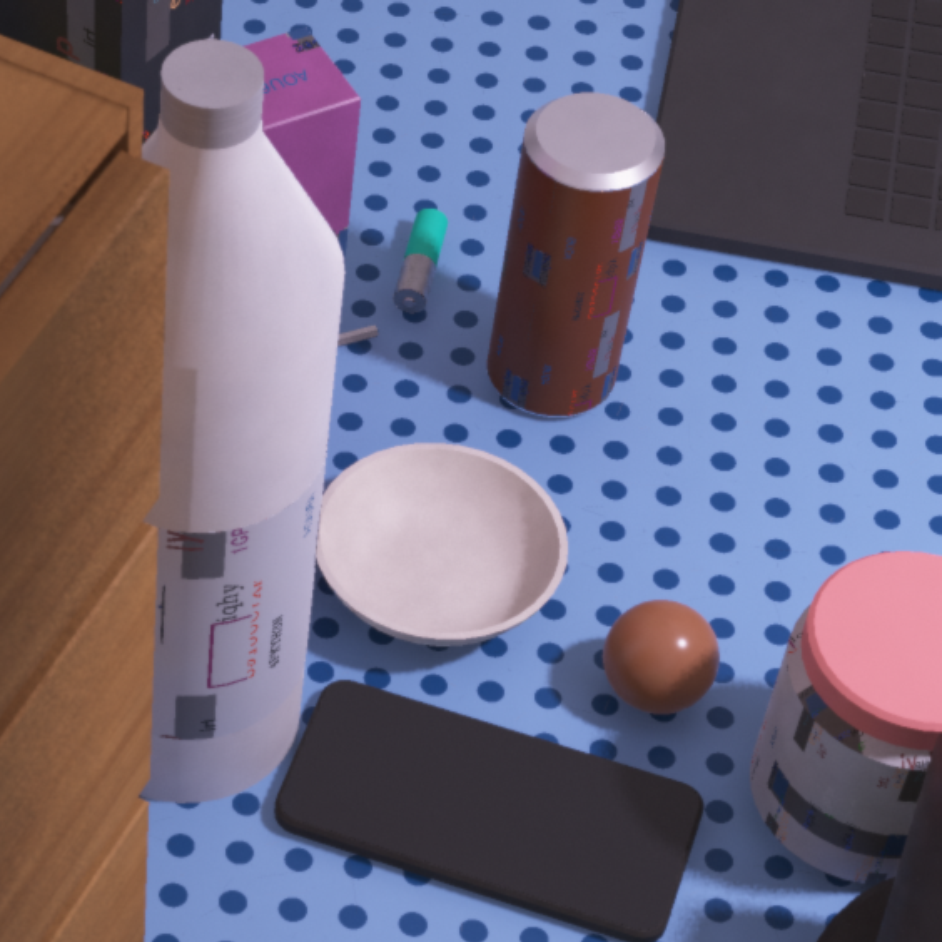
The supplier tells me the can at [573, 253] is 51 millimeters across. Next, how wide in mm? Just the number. 51
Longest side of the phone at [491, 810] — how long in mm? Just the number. 145
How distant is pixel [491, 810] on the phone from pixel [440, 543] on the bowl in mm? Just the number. 129
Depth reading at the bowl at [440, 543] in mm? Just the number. 1121
